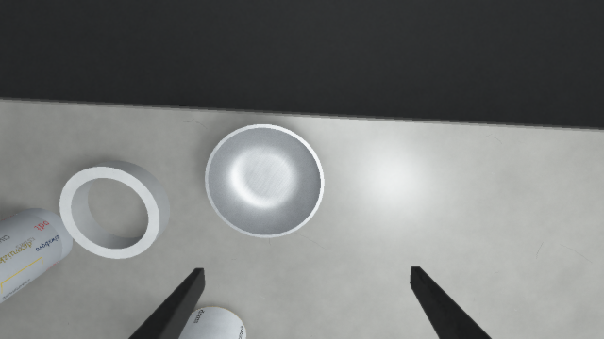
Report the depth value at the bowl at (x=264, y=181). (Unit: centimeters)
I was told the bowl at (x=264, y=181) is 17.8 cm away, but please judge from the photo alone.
Looks like 31.4 cm.

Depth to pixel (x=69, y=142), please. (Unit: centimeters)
Estimated at 31 cm.

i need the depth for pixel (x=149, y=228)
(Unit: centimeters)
Close to 30.8 cm.

